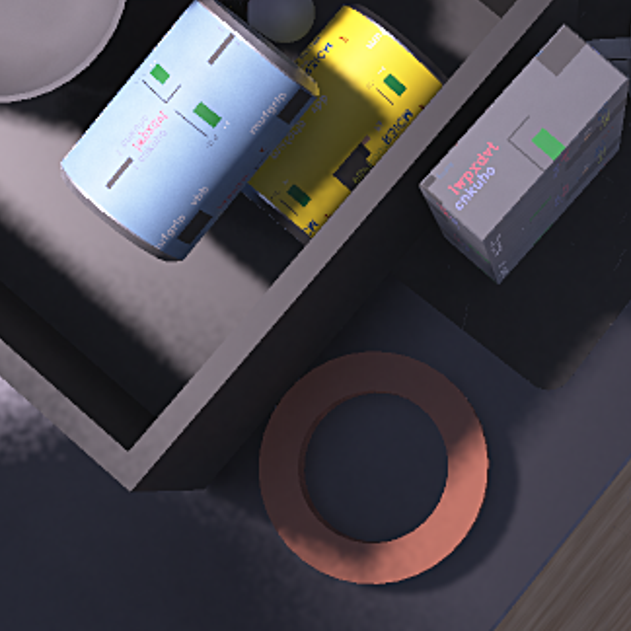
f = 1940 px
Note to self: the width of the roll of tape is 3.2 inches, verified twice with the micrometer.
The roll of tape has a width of 3.2 inches.
